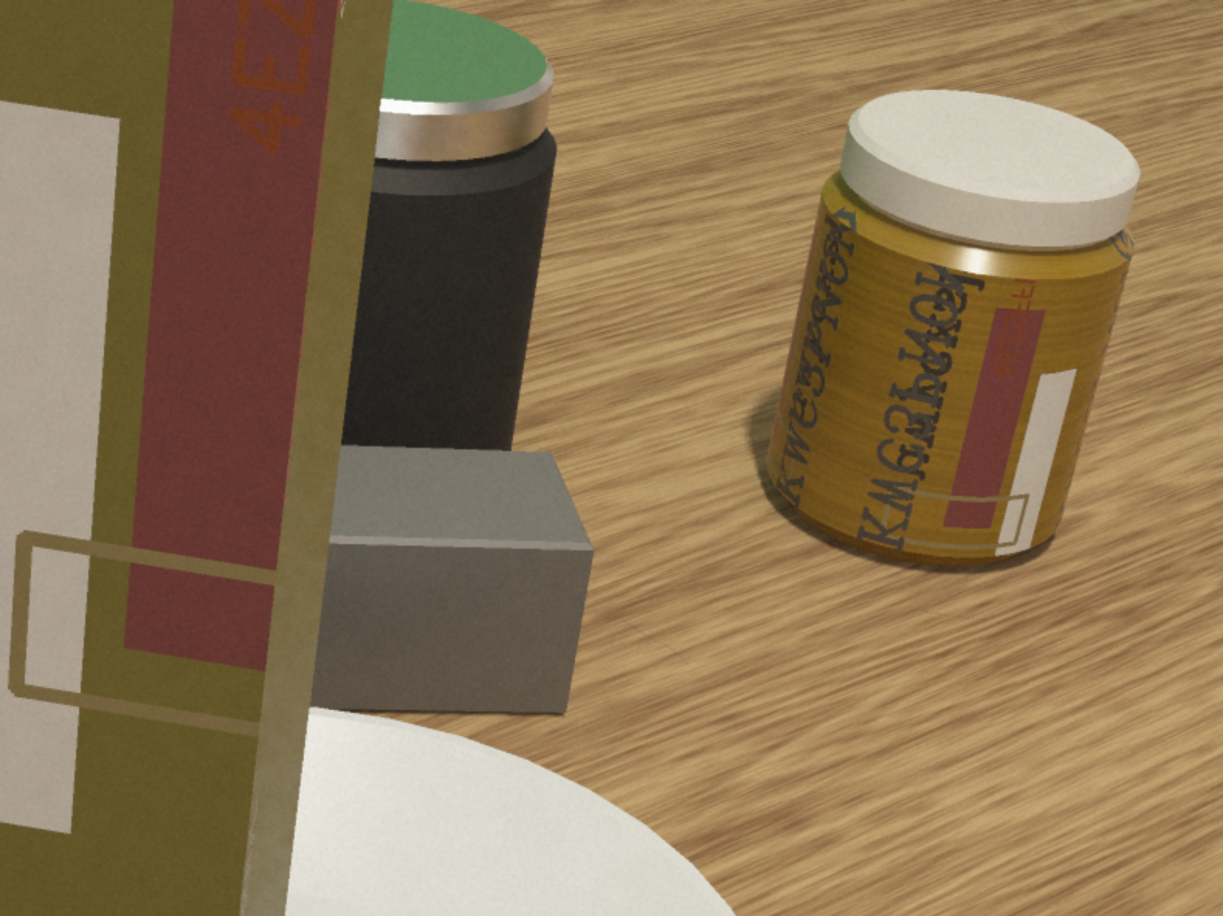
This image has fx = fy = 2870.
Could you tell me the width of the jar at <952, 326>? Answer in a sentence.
That'd be about 0.074 m.

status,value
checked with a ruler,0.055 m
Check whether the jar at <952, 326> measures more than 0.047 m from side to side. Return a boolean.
true

